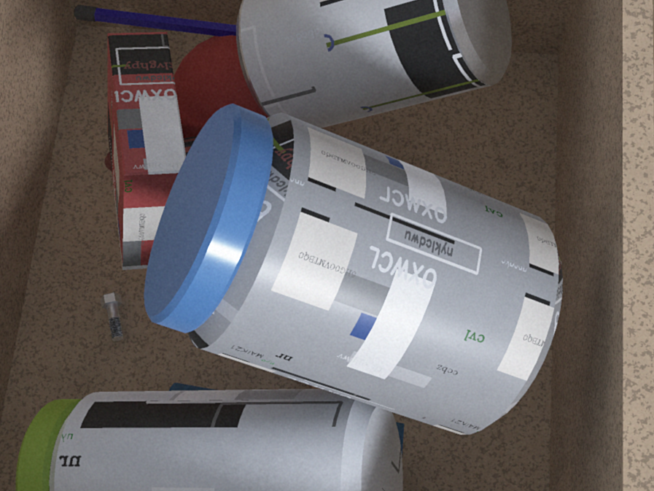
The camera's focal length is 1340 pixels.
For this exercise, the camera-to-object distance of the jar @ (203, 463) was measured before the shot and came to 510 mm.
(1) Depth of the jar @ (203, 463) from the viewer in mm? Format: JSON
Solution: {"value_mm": 510}
